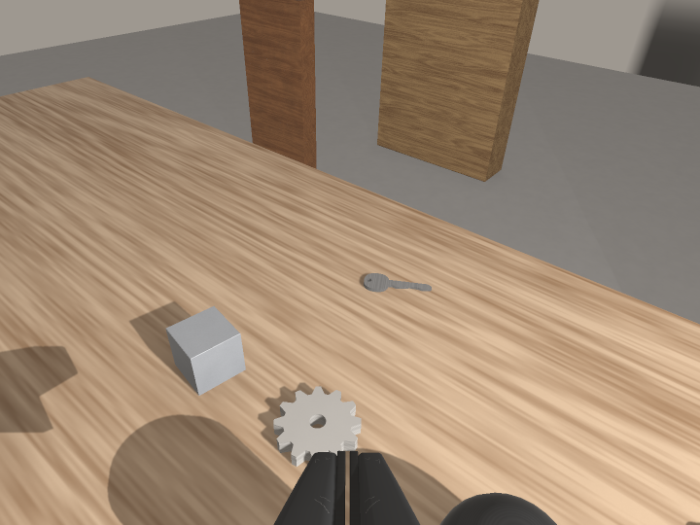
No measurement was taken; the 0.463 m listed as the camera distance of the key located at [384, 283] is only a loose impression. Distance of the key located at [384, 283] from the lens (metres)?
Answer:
0.384
